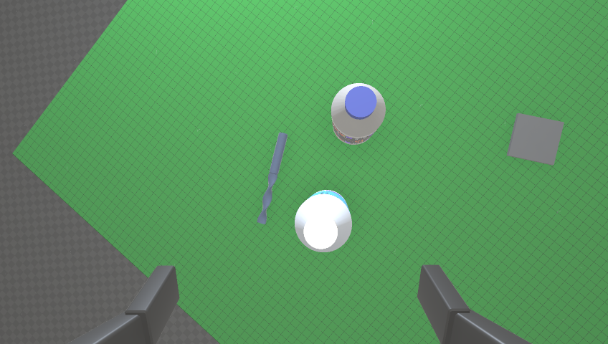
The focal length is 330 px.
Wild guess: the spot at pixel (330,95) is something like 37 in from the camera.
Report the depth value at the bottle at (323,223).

about 11.2 in

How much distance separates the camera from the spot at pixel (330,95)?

about 17.6 in

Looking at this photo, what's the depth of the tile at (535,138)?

about 16.3 in

